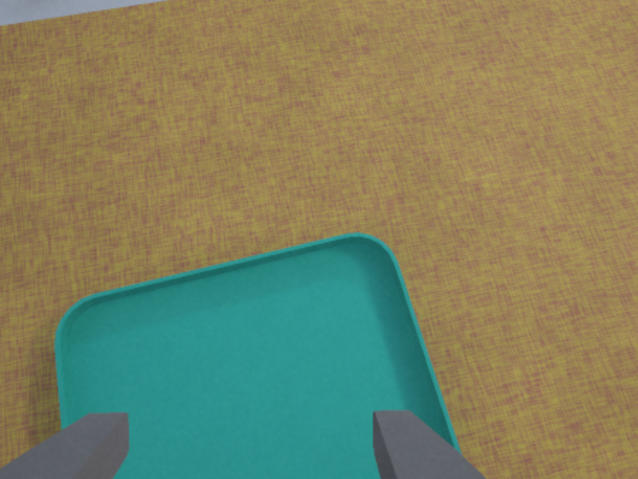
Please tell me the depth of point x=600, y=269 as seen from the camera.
0.424 m
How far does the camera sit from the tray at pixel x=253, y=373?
0.384 m
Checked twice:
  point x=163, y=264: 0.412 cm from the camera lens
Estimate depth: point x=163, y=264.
It looks closer to 0.412 m, so I'd double-check that 0.412 cm.
